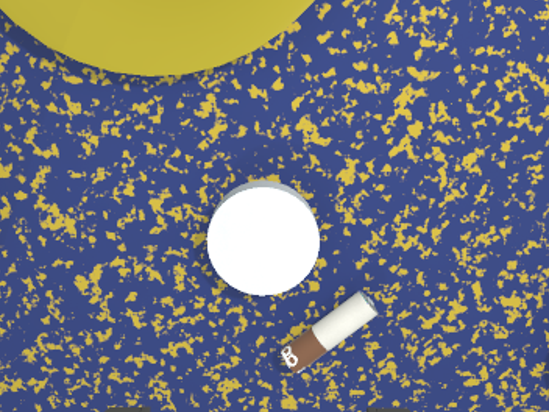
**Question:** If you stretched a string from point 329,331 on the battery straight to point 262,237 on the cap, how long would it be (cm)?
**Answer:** It comes to 5.7 cm.

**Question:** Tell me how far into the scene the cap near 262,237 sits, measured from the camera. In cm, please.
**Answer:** Approximately 30.1 cm.

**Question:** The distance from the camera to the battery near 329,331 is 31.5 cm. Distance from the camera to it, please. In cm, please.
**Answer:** That's given as 31.5 cm.

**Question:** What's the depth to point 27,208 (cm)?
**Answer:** The depth is 31.3 cm.

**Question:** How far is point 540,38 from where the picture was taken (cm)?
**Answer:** 29.9 cm from the camera.

